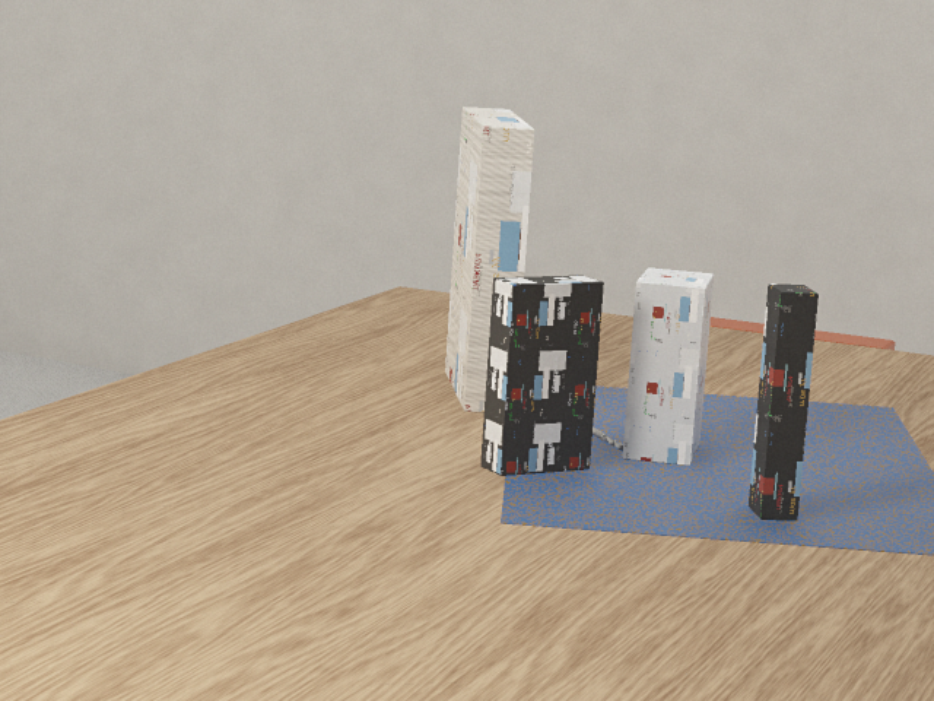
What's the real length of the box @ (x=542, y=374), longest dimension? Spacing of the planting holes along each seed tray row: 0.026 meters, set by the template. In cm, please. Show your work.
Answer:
Depth ≈ 224.1 cm
Opposite edges: (535, 471), (548, 276)
Span in pixels = √((548 - 535)² + (471 - 276)²) = 195 px
Focal length ≈ 2460 px
Physical span = depth × span in pixels / focal length = 224.1 × 195 / 2460 = 17.8 cm
